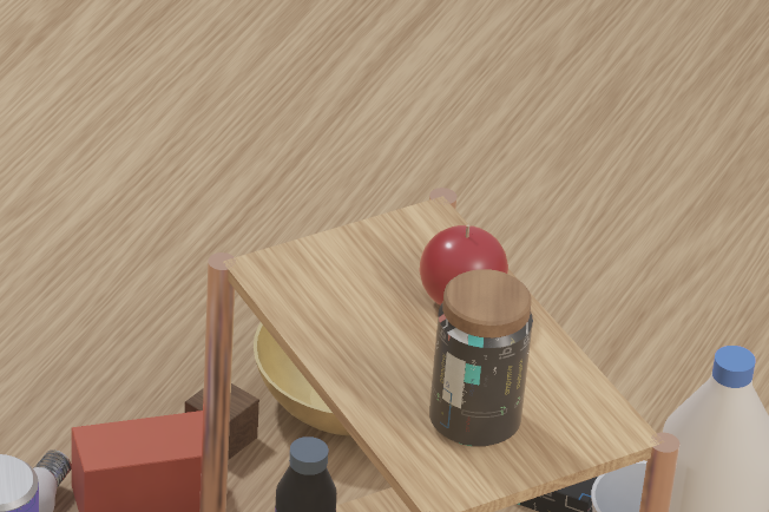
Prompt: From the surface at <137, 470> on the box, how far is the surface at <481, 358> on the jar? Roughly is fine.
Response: Roughly 0.5 m in a straight line.

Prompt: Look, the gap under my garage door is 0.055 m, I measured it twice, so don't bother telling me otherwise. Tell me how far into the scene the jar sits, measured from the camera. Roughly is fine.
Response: Approximately 2.2 m.

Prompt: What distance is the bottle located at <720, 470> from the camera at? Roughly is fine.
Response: Roughly 2.4 m from the viewpoint.

